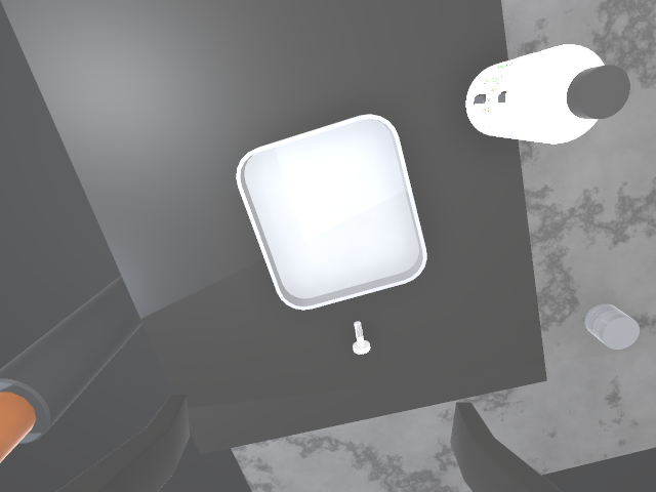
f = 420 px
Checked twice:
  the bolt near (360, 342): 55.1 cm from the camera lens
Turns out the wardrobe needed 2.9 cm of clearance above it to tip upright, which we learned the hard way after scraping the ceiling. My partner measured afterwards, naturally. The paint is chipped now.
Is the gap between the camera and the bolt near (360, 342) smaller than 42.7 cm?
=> no
